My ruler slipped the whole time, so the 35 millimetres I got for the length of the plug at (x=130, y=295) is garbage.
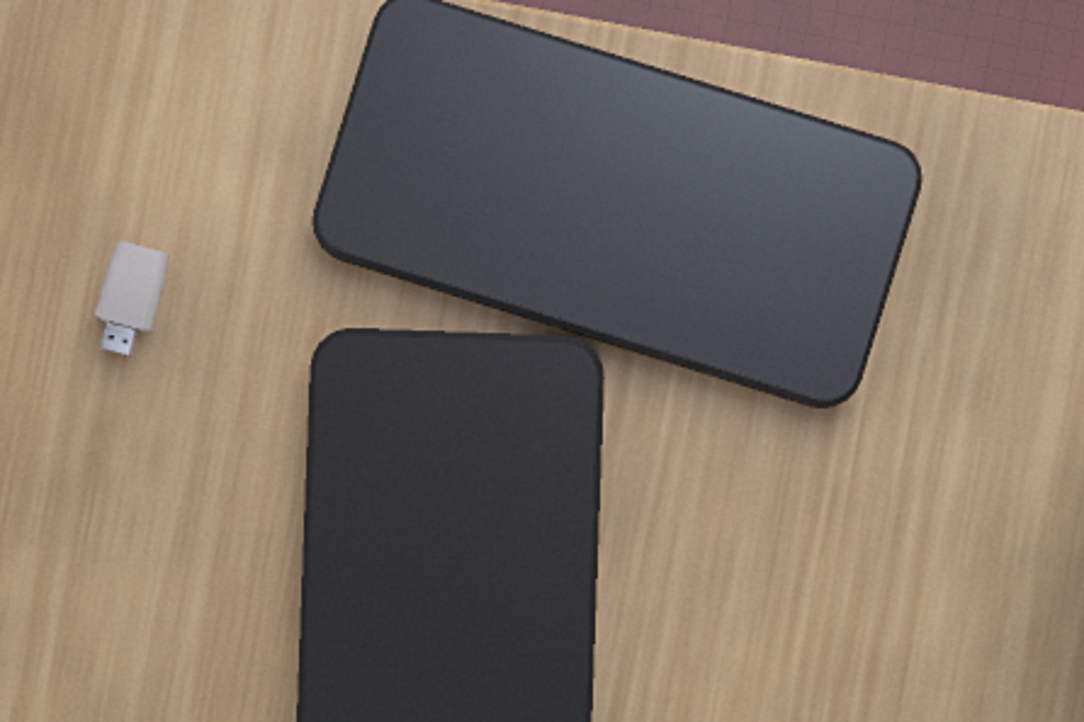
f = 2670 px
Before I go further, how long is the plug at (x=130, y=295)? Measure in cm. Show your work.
Depth ≈ 66.3 cm
Edges: (115, 350), (143, 249)
Span in pixels = sqrt((143 - 115)^2 + (350 - 249)^2) = 105 px
True span = depth * span in pixels / focal length = 66.3 * 105 / 2670 = 2.6 cm
